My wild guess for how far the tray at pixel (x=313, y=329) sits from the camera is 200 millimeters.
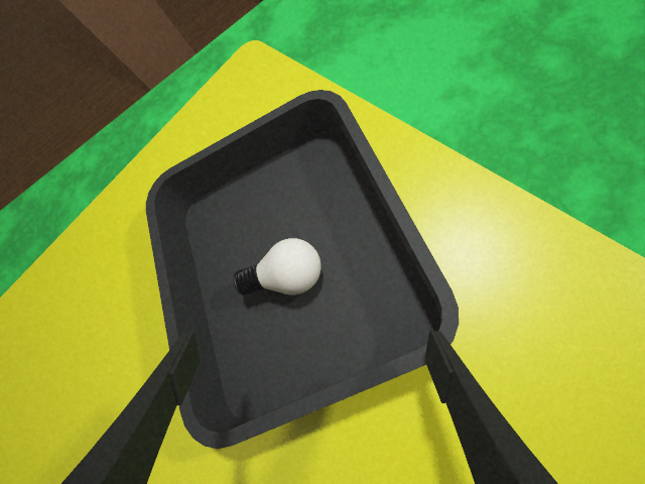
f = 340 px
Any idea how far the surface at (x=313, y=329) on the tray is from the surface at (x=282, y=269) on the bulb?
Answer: 47 millimeters
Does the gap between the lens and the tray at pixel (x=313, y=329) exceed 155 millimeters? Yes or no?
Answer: yes
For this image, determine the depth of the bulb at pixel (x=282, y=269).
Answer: 200 millimeters
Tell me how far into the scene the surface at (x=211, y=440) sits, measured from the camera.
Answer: 180 millimeters
